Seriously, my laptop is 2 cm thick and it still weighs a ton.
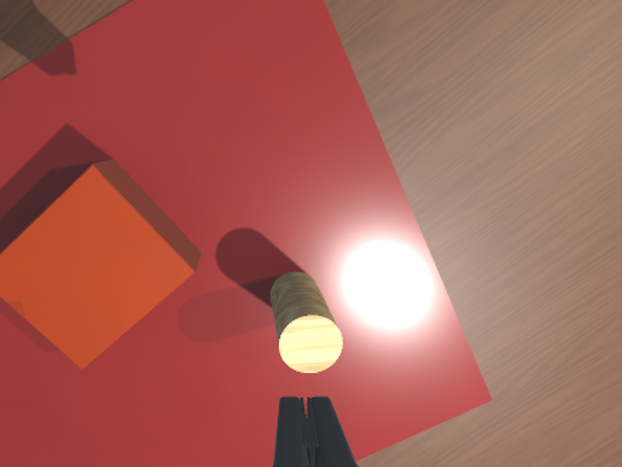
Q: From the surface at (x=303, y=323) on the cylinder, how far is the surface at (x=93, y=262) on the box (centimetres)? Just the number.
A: 11.6
